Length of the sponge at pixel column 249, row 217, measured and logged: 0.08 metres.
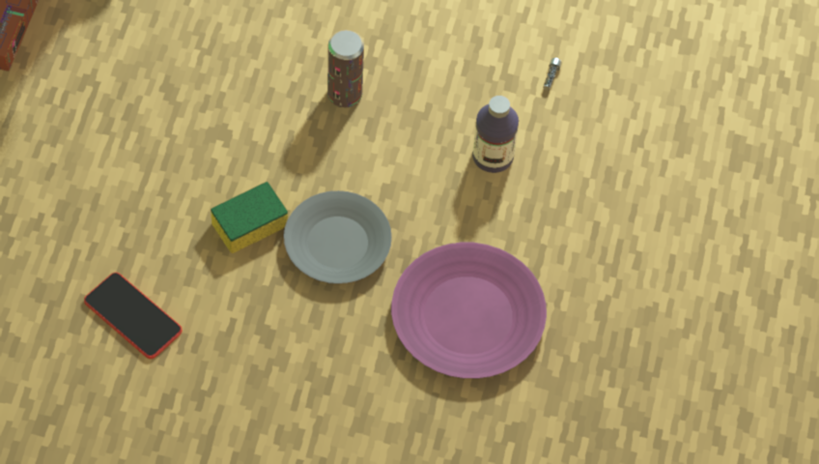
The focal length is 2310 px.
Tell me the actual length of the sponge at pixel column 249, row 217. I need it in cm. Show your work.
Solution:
Physical size ≈ 8.0 cm (your figure)
Answer: 8.0 cm
